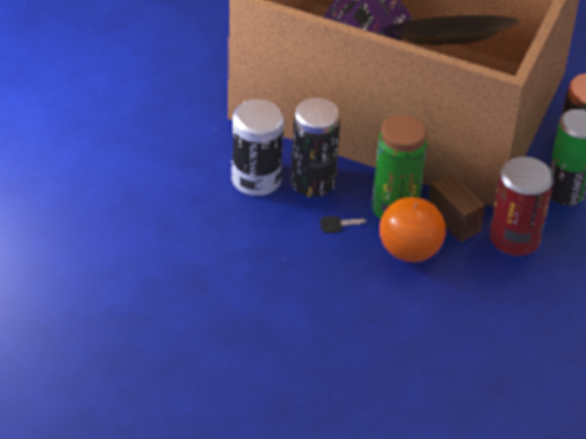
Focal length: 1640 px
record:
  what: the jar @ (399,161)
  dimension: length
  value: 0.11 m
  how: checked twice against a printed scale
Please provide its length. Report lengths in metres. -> 0.11
